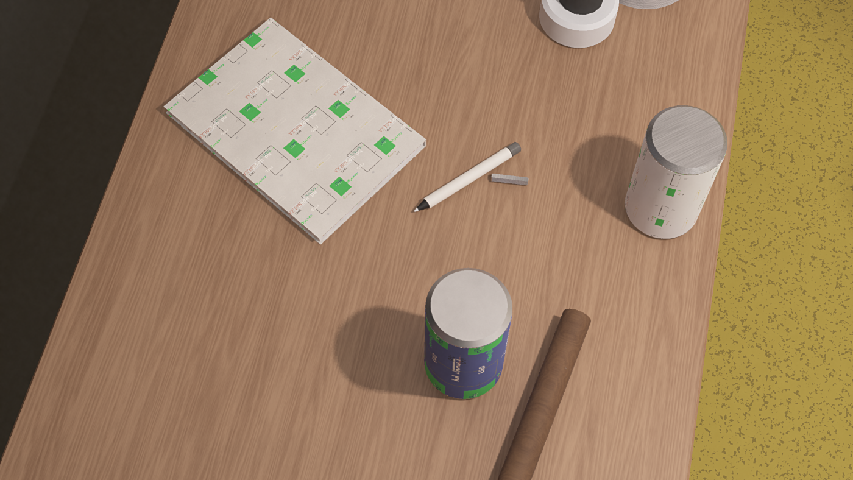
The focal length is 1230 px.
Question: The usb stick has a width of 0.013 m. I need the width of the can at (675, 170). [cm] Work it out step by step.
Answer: Distance from the camera ≈ 101.5 cm
Opposite edges: (638, 156), (710, 187)
Size in the image = √((710 − 638)² + (187 − 156)²) = 78 px
True size = distance from the camera × size in the image ÷ focal length = 101.5 × 78 ÷ 1230 = 6.4 cm
